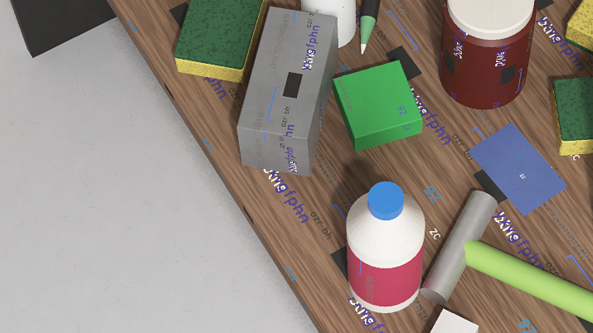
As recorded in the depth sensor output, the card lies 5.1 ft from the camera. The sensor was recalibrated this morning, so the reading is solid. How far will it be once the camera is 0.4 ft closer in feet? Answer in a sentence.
Going by the figure you gave, it's 4.7 ft.
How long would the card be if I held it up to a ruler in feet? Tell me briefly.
0.3 ft.
